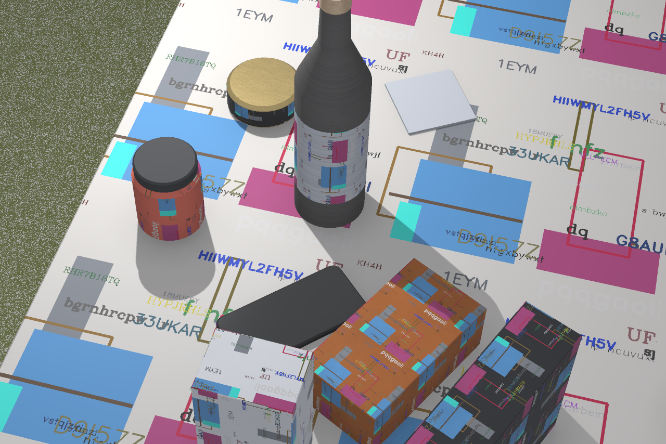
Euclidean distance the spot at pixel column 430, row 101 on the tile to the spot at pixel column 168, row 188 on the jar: 0.36 m.
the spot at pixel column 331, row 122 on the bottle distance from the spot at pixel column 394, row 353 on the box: 0.23 m.
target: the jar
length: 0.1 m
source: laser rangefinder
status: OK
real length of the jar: 0.1 m.
